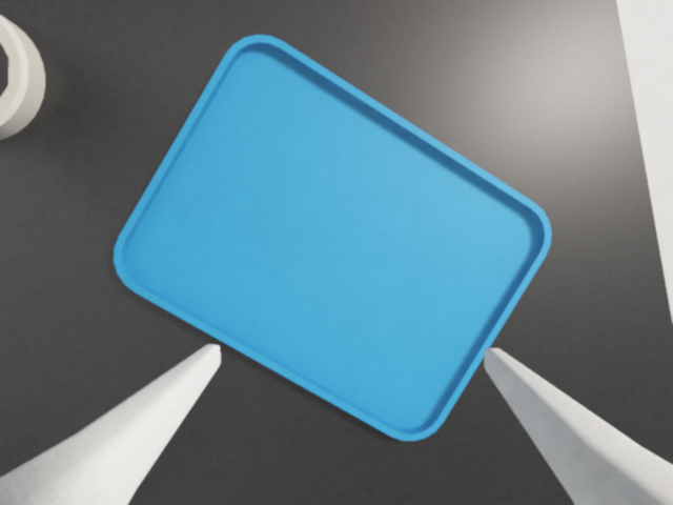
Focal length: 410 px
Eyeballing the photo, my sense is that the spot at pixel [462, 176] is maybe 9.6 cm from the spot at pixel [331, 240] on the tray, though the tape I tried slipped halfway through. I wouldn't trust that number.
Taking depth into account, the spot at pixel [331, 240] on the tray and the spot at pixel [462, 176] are 11 cm apart.
